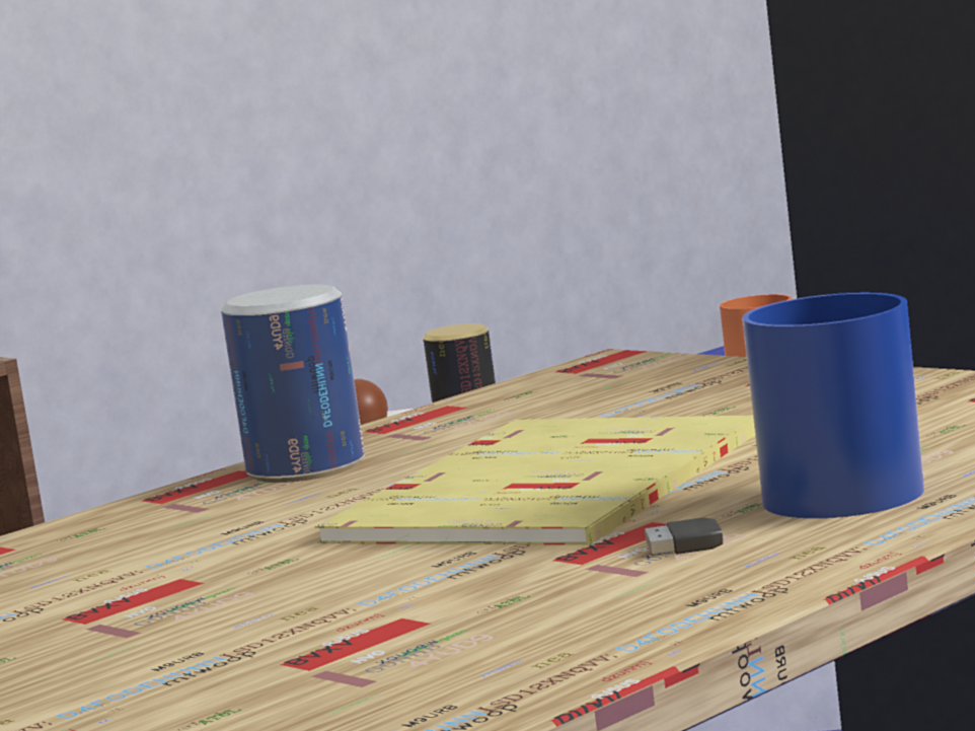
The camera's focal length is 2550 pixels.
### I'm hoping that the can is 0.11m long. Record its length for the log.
0.12m

